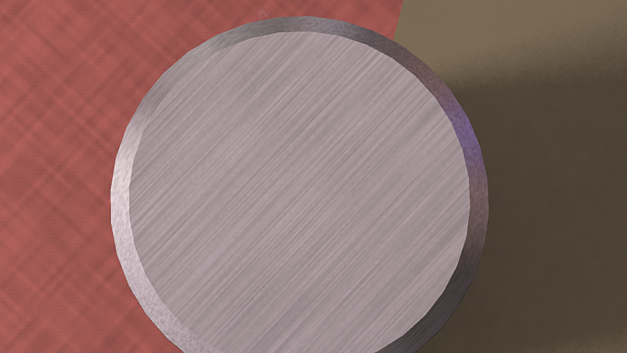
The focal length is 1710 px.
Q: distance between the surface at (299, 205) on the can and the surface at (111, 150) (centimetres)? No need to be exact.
12 centimeters

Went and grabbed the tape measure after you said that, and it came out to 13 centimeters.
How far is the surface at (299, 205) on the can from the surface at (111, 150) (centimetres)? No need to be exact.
13 centimeters

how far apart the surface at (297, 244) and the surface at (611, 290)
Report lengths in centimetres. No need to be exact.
14 centimeters

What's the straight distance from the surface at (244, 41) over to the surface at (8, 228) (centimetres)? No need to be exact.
14 centimeters

